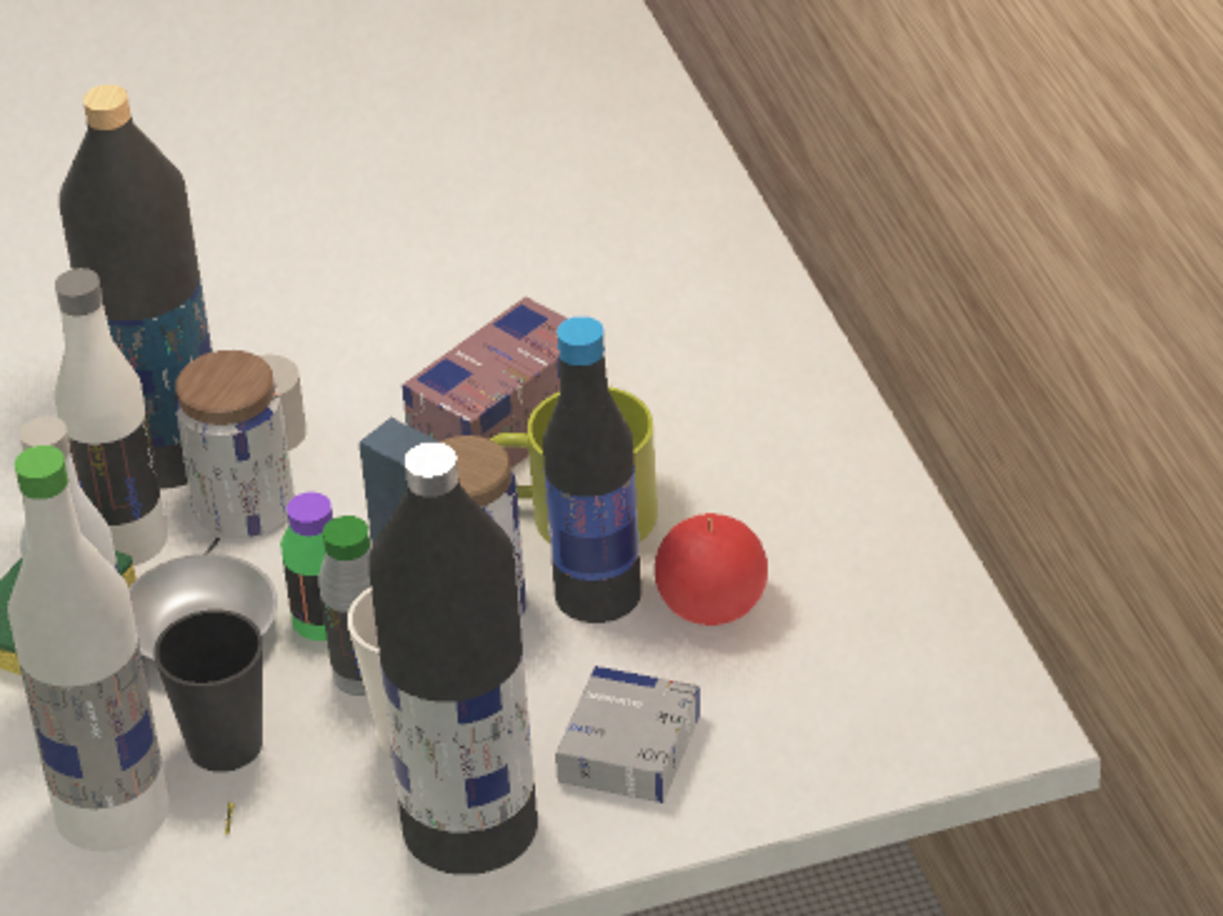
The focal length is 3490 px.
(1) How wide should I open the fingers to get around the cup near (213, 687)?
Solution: Roughly 0.06 metres.
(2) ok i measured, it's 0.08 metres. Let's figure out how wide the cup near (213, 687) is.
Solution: 0.08 metres.
